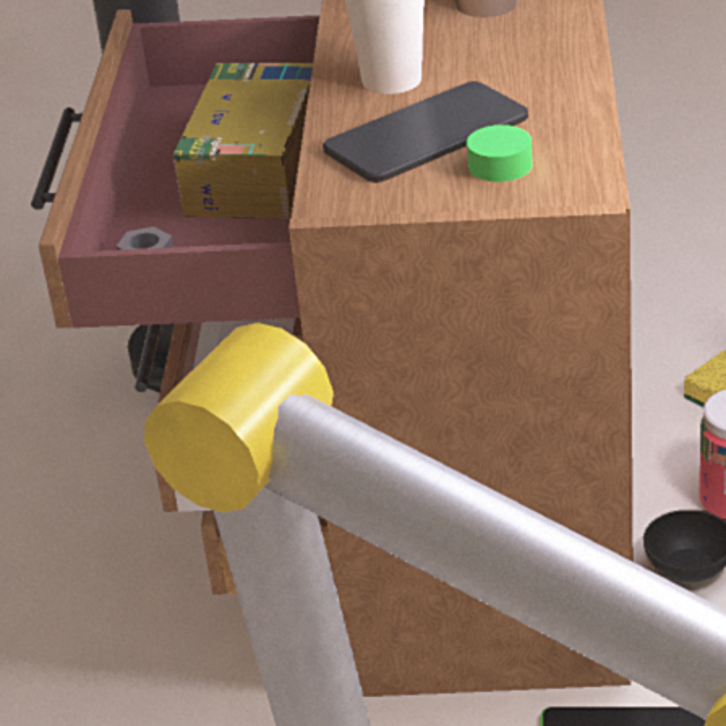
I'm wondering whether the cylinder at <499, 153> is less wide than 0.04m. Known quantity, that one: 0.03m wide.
Yes.

